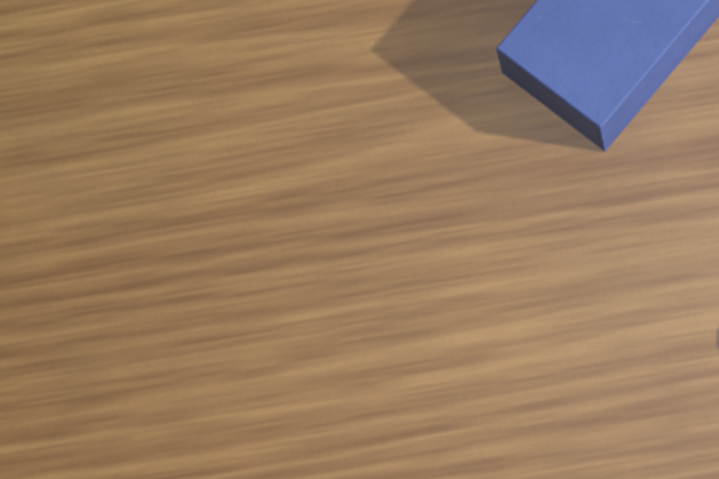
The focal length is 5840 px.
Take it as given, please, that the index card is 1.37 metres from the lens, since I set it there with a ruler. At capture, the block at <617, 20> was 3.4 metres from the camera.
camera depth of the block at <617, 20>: 3.4 metres
